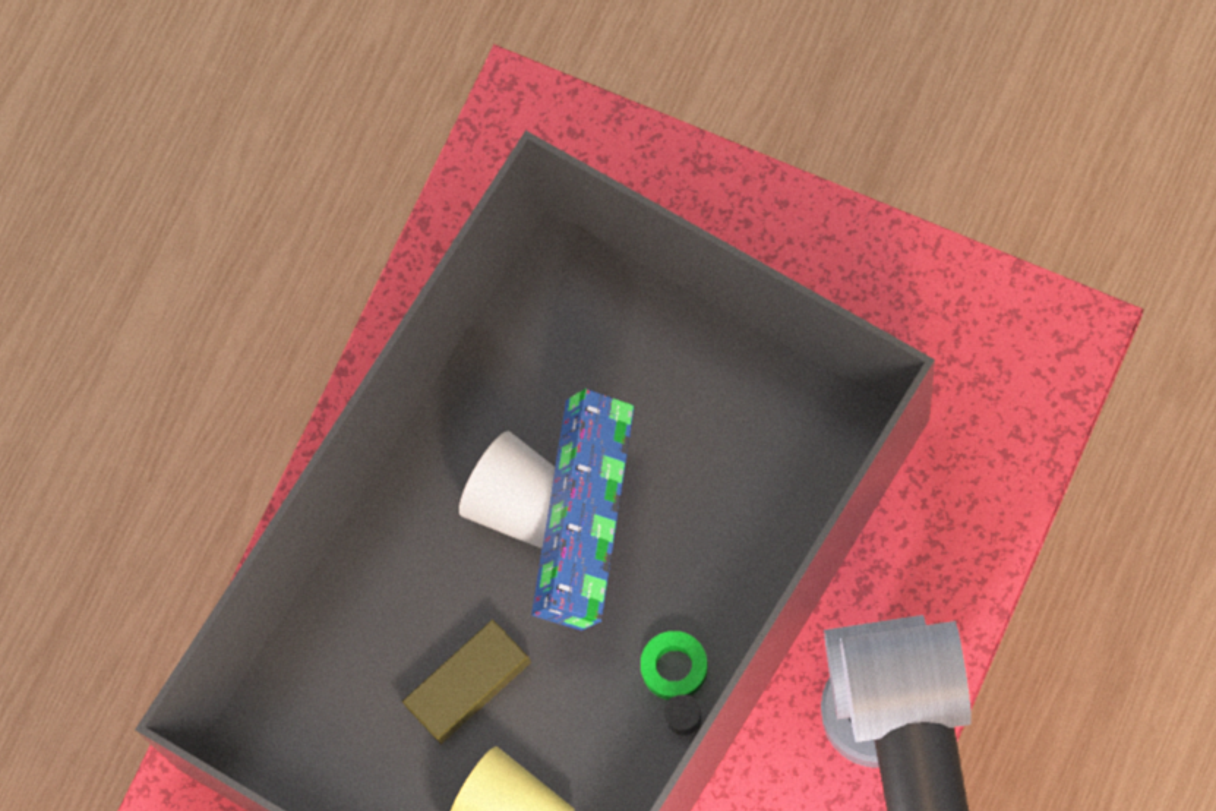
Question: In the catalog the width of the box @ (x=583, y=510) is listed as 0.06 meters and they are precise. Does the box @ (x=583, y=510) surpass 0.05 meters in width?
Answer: yes

